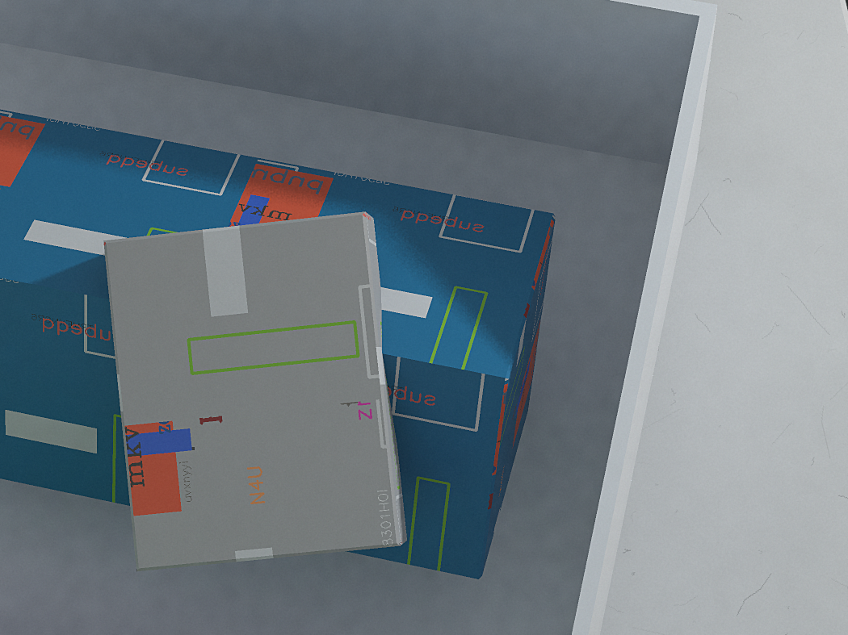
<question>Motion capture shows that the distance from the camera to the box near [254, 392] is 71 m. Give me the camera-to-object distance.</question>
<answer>It looks closer to 70.7 centimeters, so I'd double-check that 71 m.</answer>
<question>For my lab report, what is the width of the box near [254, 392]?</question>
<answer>around 7 centimeters</answer>
